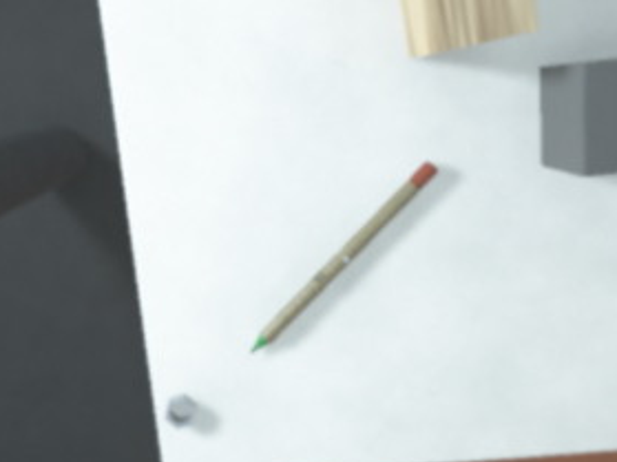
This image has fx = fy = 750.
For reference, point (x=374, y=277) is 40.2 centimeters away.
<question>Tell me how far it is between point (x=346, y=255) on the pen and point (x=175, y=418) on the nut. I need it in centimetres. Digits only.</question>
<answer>13</answer>
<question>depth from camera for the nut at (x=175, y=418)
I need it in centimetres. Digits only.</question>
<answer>40.3</answer>
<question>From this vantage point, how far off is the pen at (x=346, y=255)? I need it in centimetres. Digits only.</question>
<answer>39</answer>
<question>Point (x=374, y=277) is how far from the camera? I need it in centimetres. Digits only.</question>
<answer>40.2</answer>
